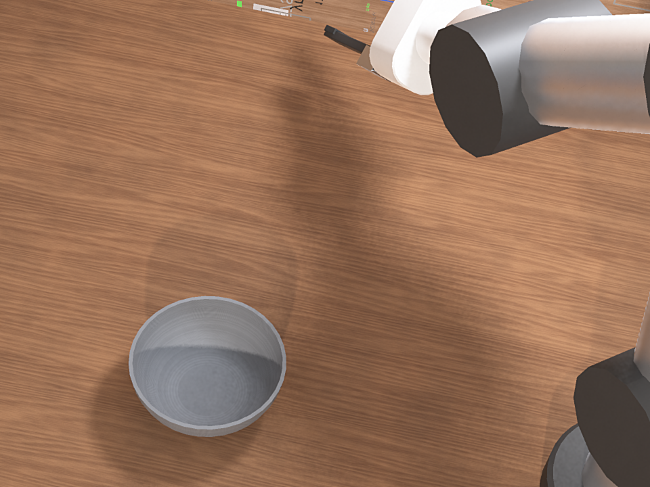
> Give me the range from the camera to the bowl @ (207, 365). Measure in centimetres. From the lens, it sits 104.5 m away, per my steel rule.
Roughly 104.5 centimeters. The 104.5 m figure must have the wrong number or unit.
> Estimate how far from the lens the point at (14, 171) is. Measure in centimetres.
116.3 centimeters, roughly.
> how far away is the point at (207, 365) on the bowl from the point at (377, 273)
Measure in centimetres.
They're about 18.5 centimeters apart.
